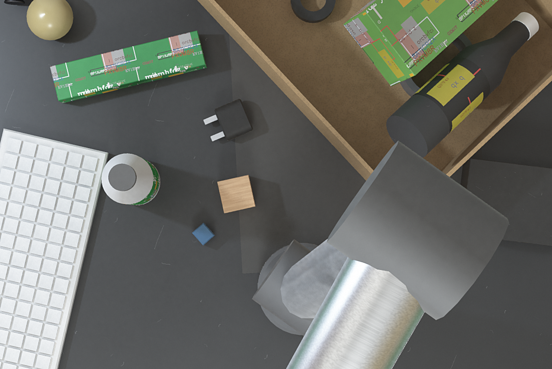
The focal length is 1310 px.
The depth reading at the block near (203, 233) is 159 centimeters.
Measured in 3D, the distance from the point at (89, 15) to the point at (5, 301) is 36.4 centimeters.
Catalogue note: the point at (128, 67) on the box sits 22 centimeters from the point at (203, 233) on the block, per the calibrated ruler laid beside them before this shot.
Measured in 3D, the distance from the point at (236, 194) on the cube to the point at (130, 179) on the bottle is 17.8 centimeters.
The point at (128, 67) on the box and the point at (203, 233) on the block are 22 centimeters apart.
